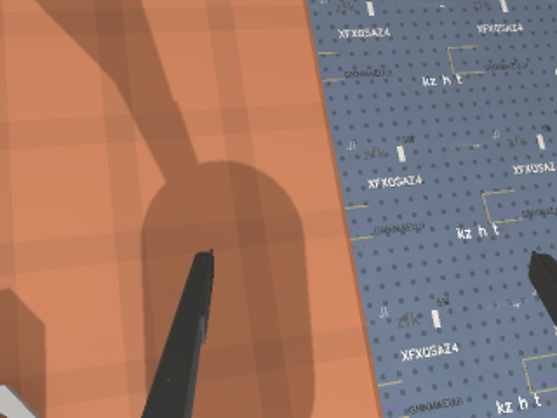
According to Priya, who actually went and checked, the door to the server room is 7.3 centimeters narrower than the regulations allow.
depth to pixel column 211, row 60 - 18.4 centimeters
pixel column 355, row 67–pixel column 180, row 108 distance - 82.8 centimeters
